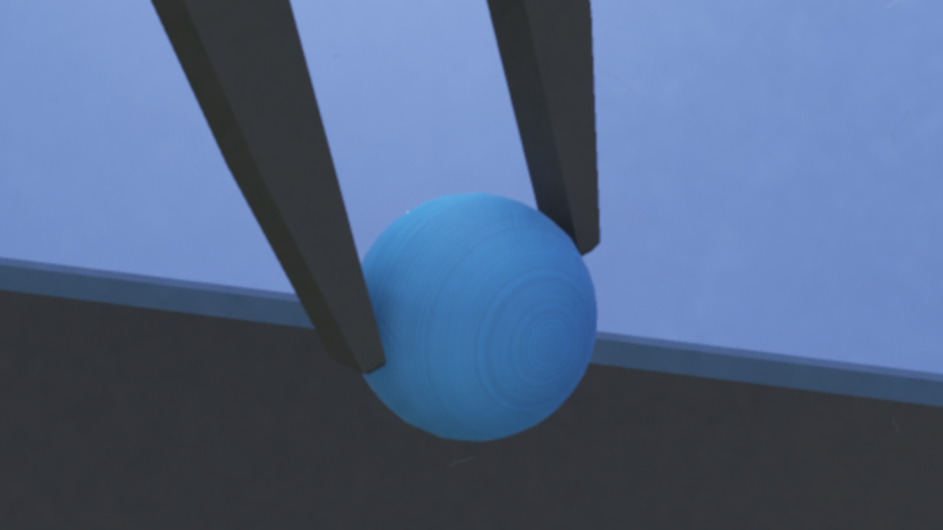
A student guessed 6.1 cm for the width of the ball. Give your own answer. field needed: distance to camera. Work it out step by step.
Actual size ≈ 5.8 cm
Edges: (375, 319), (595, 314)
Size in the image = sqrt((595 - 375)^2 + (319 - 314)^2) = 220 px
Focal length ≈ 2300 px
Distance from the camera = focal length * actual size / size in the image = 2300 * 5.8 / 220 = 60.6 cm
